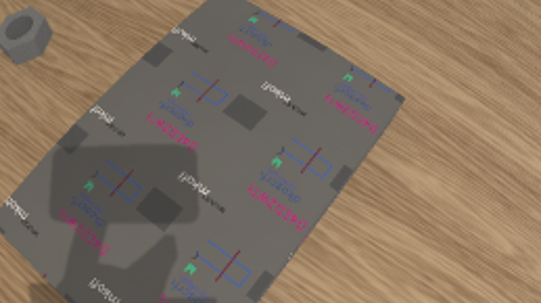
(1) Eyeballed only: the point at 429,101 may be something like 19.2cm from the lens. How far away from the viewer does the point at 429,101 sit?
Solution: Roughly 31.7cm
